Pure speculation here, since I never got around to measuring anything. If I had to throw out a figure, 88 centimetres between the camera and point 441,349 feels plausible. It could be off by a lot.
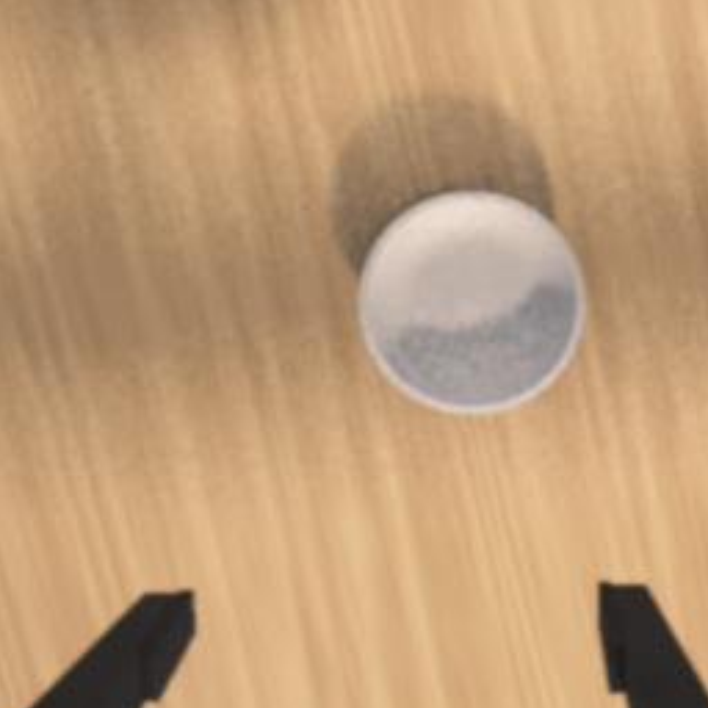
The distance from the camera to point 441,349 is 42.6 centimetres.
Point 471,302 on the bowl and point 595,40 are 11.4 centimetres apart.
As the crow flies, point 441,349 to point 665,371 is 9 centimetres.
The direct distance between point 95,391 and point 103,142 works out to 10.1 centimetres.
